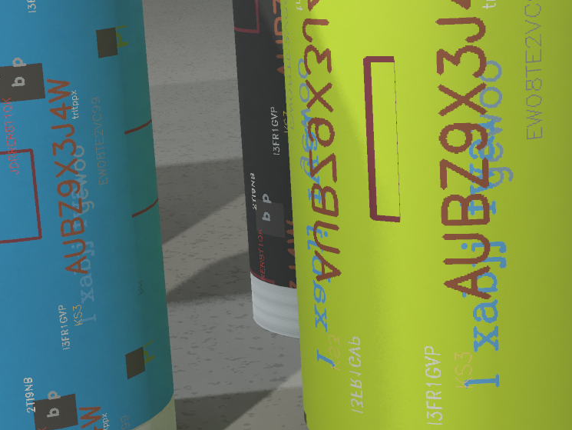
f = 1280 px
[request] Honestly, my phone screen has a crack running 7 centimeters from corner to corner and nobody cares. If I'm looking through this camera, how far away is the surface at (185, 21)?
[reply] That's 151.9 centimeters.
